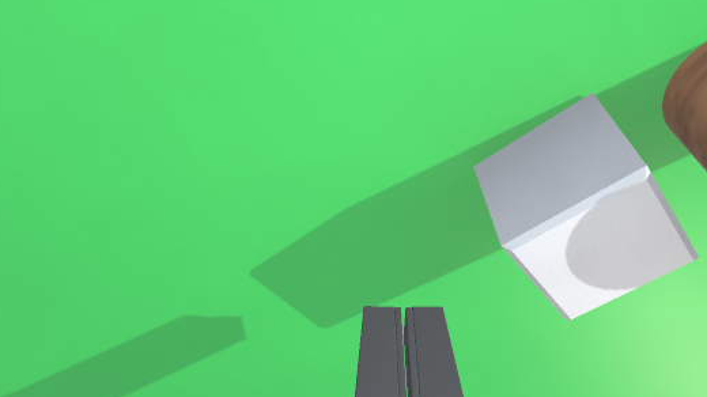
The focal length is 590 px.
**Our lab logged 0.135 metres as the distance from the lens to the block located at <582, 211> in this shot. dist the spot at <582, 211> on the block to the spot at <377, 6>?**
0.067 metres

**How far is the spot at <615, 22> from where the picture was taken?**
0.146 metres

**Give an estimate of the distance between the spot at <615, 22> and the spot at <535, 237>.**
0.057 metres

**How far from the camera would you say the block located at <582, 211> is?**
0.135 metres

